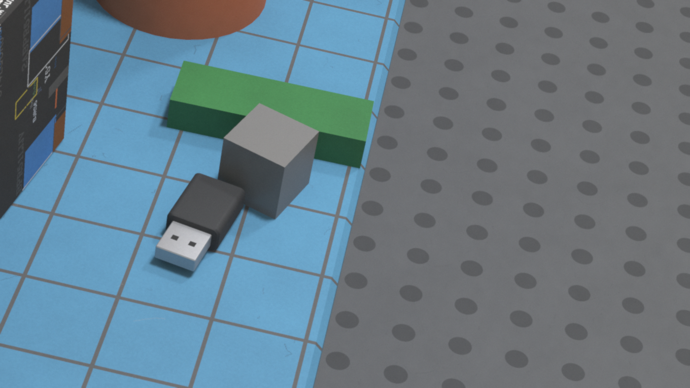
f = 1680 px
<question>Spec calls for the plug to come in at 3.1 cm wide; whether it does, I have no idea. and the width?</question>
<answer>1.7 cm.</answer>
